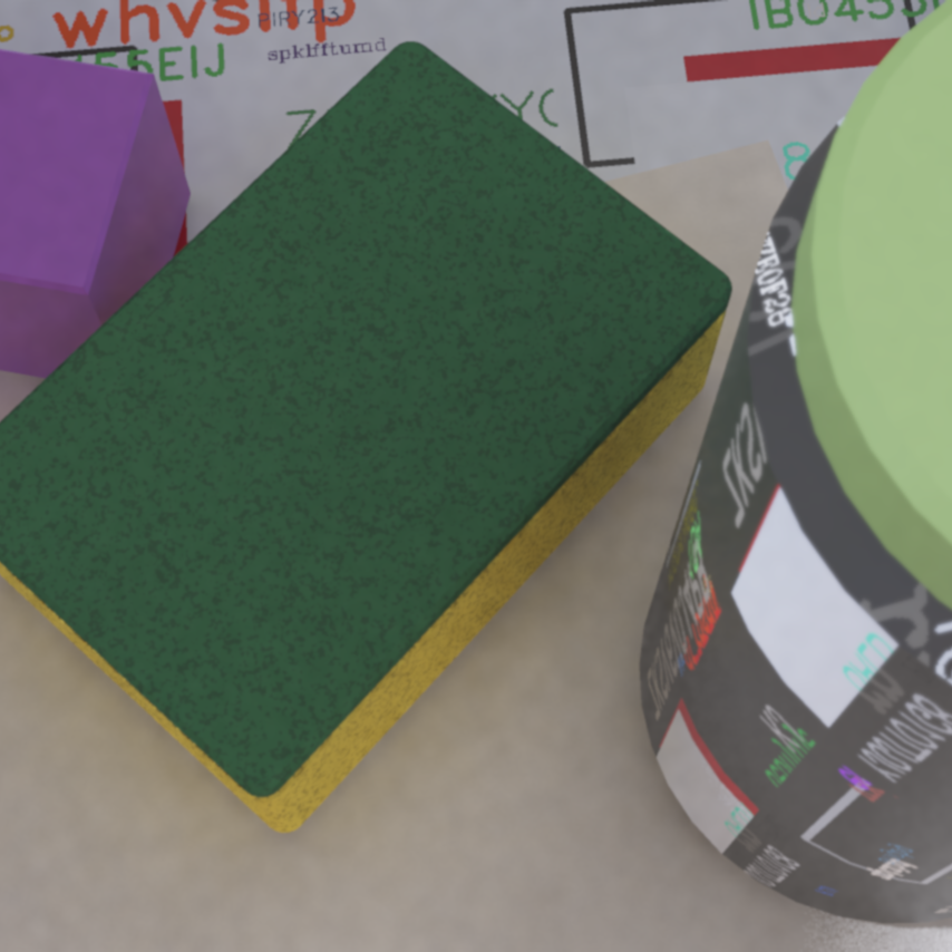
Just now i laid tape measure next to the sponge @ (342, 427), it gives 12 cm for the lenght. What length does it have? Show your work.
Physical span = 12.0 cm (given)
No estimate is needed, so the answer is 12.0 cm.
